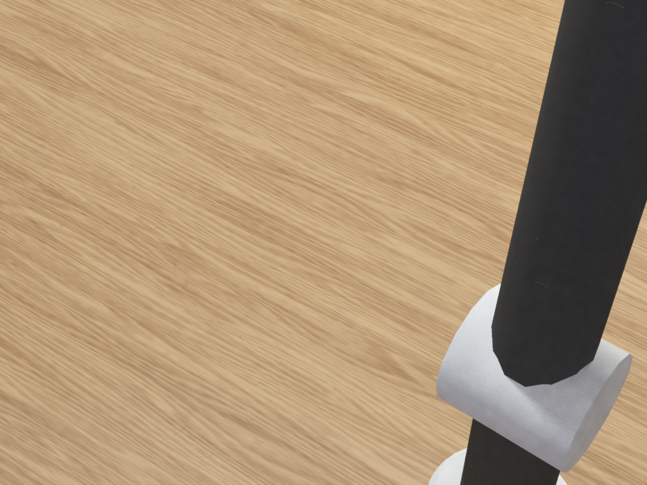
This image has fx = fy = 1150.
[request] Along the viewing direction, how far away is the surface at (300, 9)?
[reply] 1031 mm
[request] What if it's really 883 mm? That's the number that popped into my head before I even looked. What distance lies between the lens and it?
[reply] 1031 mm
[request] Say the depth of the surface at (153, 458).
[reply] 708 mm
